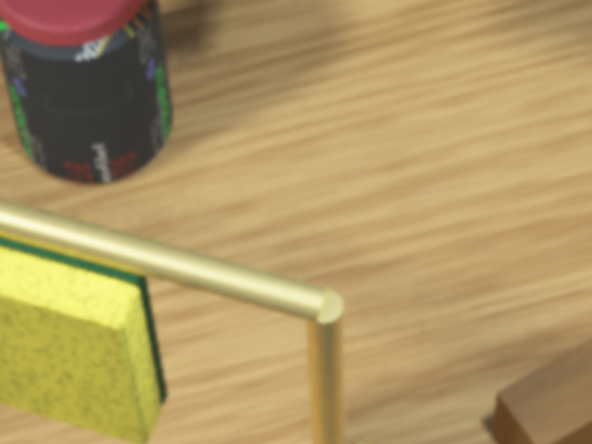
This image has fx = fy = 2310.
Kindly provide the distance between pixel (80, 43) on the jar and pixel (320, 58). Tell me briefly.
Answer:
Roughly 180 millimeters in a straight line.
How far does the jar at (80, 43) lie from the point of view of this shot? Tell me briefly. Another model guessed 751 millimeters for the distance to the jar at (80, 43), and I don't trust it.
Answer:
1065 millimeters from the camera.
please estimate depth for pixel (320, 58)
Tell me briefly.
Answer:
About 1206 millimeters from the camera.
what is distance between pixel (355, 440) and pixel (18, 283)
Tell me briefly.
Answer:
I get 299 millimeters.
